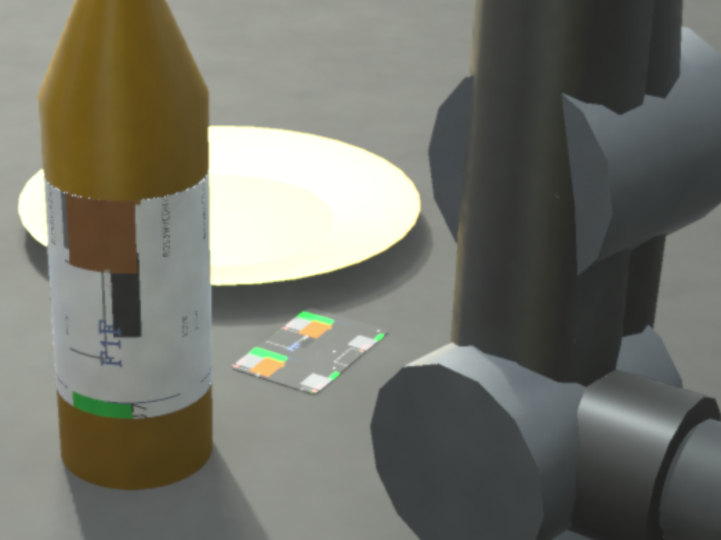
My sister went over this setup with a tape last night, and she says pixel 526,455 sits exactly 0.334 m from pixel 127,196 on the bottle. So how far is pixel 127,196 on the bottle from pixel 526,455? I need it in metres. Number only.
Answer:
0.334
